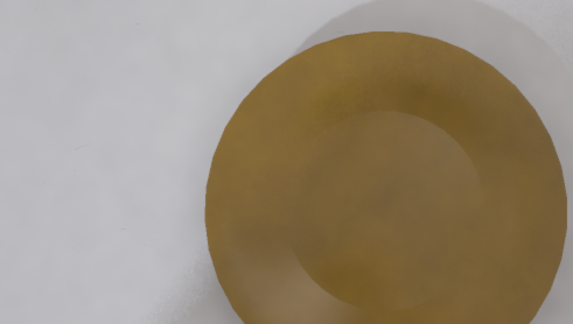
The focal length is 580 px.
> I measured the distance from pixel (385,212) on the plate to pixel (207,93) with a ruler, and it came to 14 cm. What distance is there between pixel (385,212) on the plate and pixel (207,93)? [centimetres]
14
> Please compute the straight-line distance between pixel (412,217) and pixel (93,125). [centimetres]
21
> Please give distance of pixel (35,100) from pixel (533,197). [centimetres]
33
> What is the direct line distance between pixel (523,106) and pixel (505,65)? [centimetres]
4
